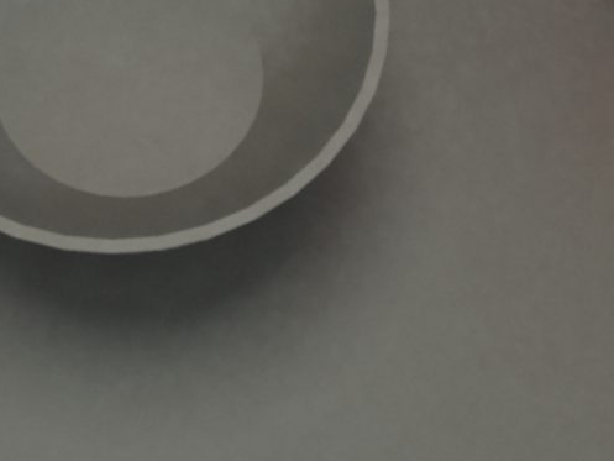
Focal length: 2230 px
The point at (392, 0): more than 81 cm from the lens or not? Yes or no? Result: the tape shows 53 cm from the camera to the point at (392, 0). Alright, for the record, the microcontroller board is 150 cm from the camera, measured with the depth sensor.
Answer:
no
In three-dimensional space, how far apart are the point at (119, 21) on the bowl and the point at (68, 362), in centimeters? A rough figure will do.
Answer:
8 cm
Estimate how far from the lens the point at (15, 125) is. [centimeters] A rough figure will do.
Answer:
51 cm
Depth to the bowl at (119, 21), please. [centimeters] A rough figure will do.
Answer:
52 cm
